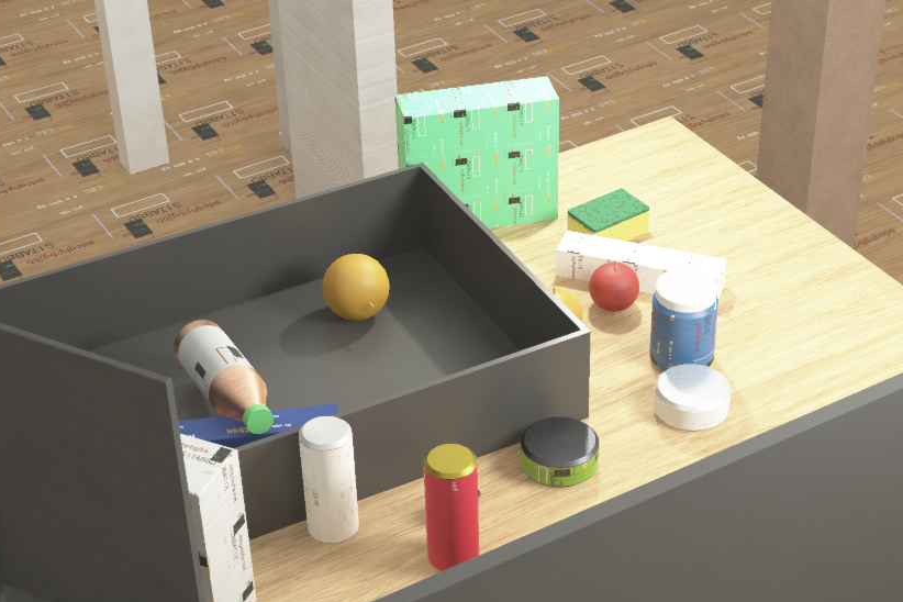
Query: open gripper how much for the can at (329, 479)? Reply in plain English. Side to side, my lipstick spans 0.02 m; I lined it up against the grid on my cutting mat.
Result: Probably around 0.05 m.
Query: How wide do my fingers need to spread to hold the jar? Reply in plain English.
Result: 0.07 m or so.
